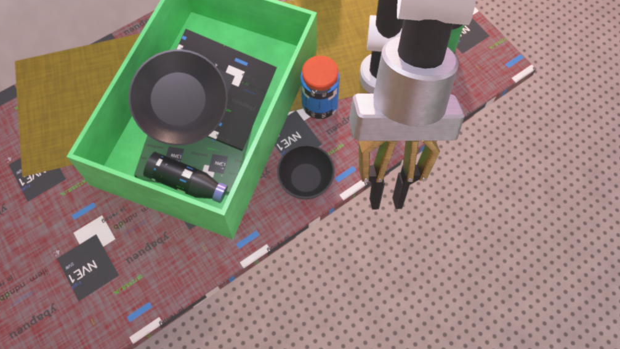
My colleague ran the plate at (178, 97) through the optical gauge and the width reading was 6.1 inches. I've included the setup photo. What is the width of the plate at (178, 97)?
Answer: 6.1 inches
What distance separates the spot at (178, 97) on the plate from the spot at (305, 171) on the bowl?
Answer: 9.7 inches
